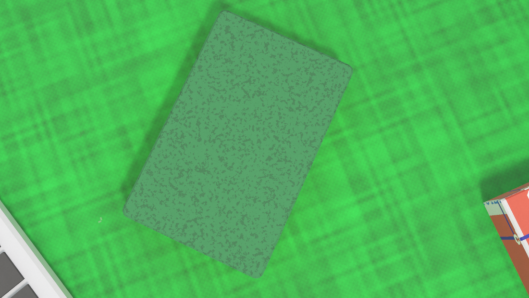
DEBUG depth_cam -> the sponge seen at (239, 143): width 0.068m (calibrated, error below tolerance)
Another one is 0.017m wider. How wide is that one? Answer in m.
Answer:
0.085m
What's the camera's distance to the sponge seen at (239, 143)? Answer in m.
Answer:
approx. 0.326m
